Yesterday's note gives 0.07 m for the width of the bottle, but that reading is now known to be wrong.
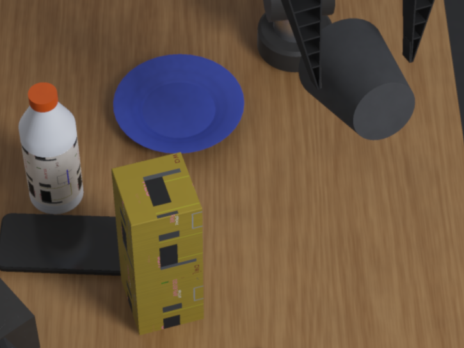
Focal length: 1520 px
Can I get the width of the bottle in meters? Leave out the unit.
0.06
